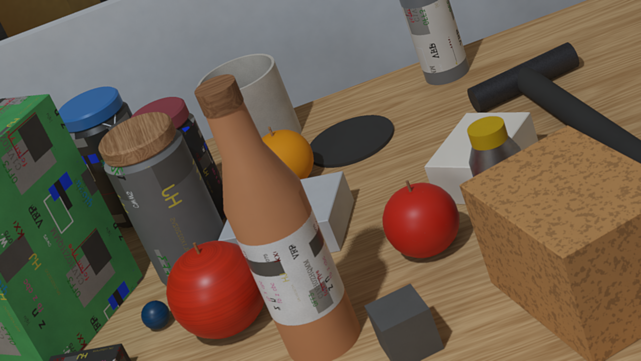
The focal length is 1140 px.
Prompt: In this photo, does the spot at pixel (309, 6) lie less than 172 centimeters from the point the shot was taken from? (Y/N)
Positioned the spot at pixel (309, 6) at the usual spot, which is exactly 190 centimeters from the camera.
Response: N

